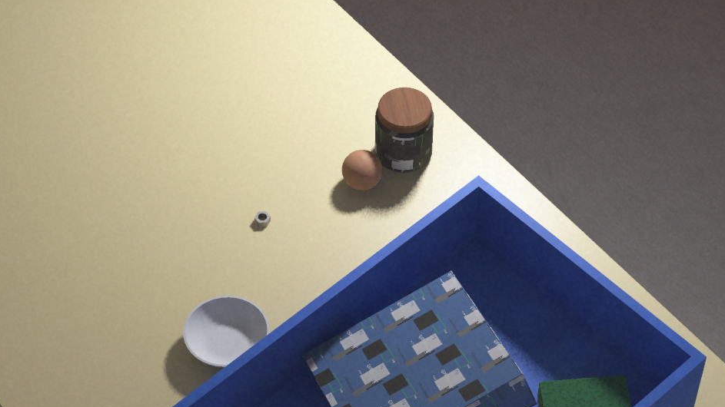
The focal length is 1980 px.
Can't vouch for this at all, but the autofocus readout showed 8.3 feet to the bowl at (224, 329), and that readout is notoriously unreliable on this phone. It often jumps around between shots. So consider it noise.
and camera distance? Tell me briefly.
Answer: Roughly 8.6 feet from the viewpoint.
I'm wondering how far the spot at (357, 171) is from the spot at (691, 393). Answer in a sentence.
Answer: I get 1.8 feet.
